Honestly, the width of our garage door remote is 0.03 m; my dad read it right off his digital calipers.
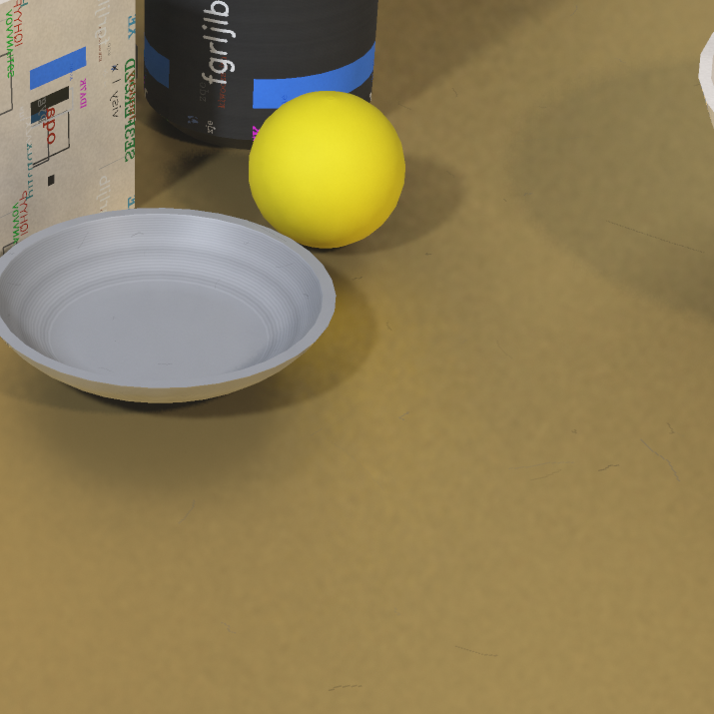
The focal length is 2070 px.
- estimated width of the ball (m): 0.039
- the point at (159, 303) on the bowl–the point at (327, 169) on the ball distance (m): 0.053
